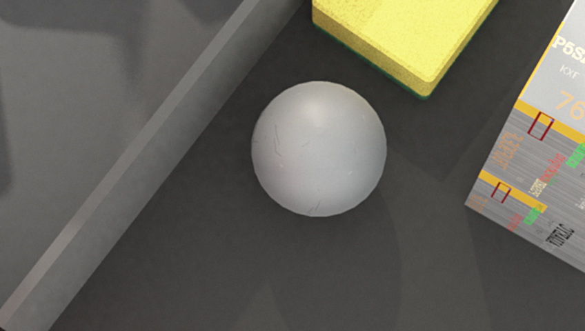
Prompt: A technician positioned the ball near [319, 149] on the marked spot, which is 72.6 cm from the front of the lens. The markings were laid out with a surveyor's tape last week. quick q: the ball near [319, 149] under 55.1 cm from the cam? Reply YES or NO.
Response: NO.

